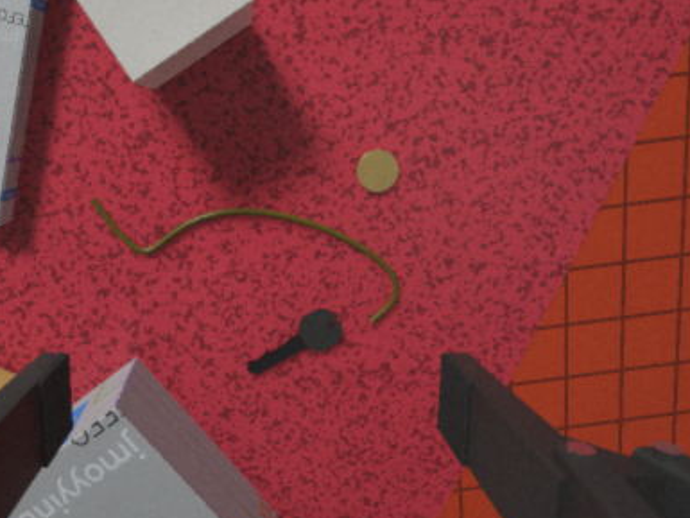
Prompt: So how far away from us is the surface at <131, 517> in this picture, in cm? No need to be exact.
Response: 24

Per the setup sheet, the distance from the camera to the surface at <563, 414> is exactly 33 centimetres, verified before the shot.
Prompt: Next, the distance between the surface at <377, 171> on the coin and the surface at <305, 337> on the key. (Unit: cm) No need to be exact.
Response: 9

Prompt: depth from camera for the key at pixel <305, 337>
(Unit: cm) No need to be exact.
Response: 29

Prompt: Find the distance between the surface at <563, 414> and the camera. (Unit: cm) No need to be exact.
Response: 33

